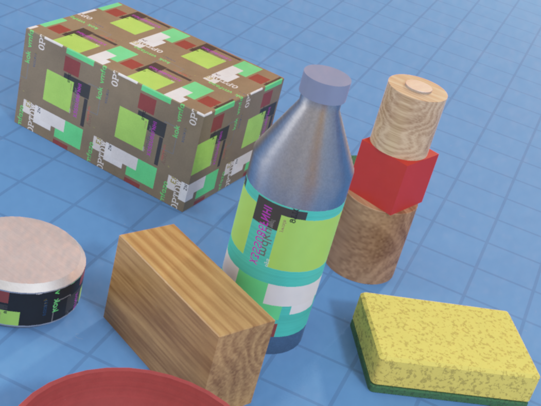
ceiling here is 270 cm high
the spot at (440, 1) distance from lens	149.8 cm
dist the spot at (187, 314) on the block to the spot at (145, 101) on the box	25 cm
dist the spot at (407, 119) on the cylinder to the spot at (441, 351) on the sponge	16.5 cm
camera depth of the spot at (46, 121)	87.6 cm
